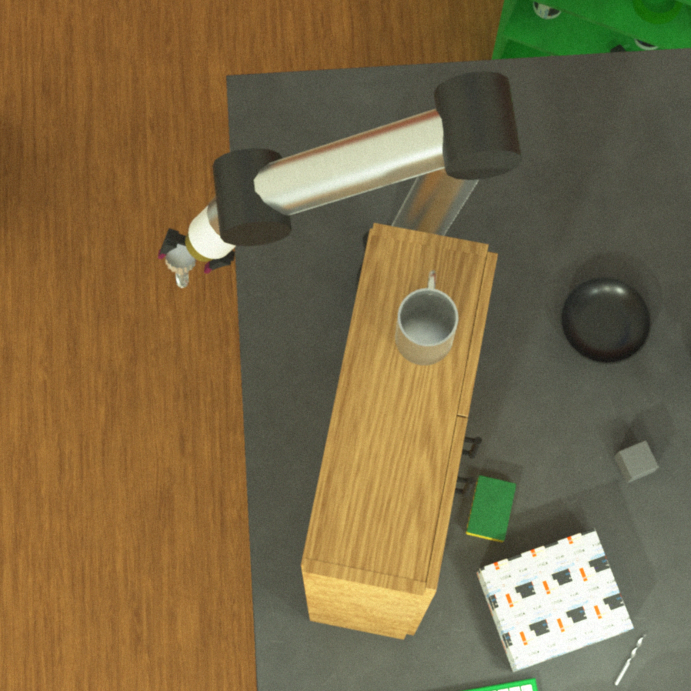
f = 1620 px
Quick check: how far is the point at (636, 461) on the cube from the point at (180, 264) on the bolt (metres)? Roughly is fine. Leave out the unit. 0.8
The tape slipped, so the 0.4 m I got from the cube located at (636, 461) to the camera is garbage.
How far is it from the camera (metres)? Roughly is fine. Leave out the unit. 2.7
